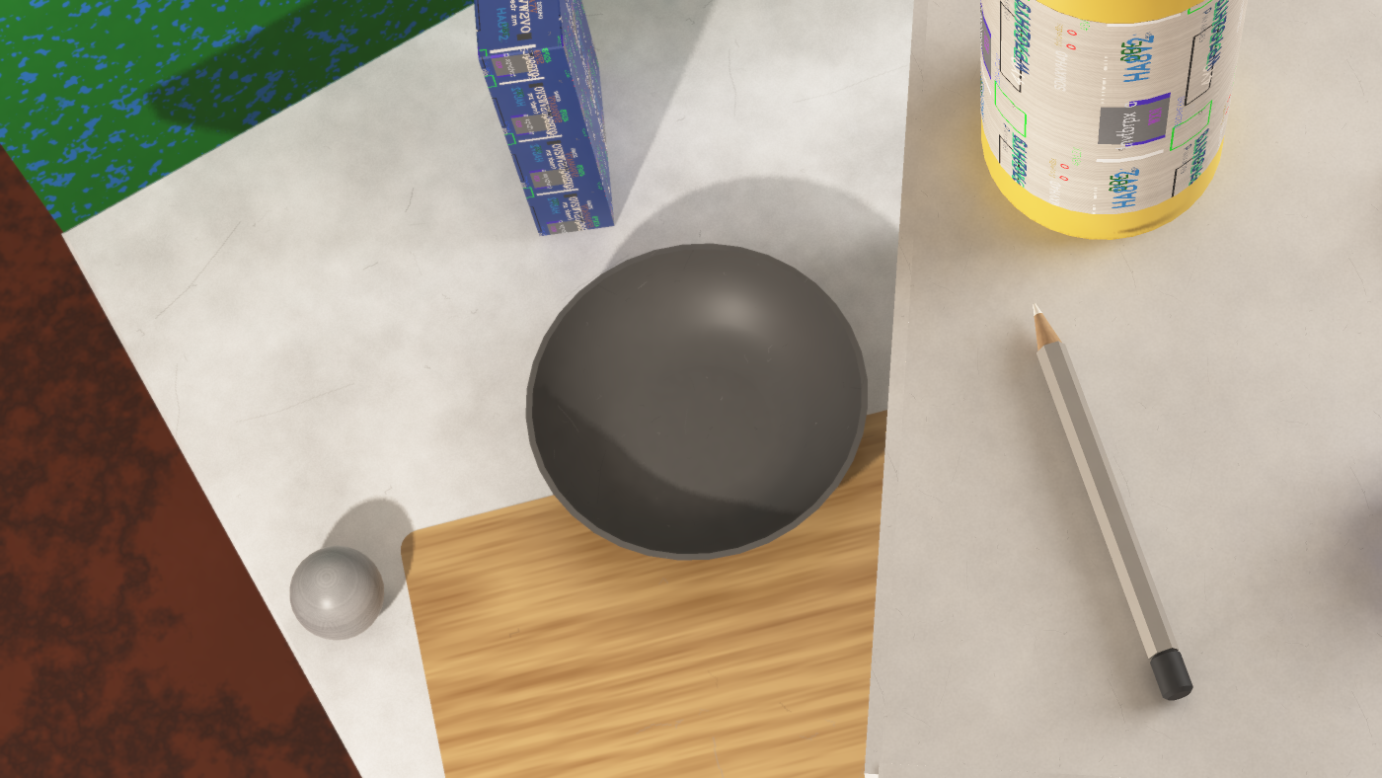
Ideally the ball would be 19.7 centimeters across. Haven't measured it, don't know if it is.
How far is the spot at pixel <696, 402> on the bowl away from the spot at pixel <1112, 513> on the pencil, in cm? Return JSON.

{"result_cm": 60.8}

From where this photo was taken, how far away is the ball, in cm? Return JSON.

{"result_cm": 120.9}

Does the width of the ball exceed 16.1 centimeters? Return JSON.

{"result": false}

